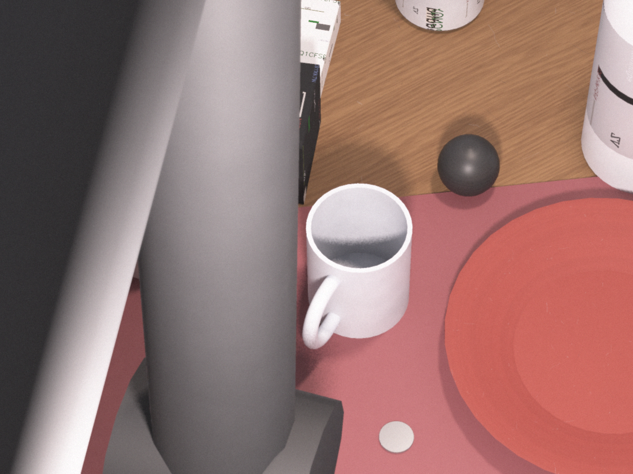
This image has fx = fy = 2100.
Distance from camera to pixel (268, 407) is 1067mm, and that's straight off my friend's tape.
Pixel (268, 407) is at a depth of 1067mm.
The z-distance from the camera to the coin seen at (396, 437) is 1348mm.
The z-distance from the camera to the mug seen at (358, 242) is 1411mm.
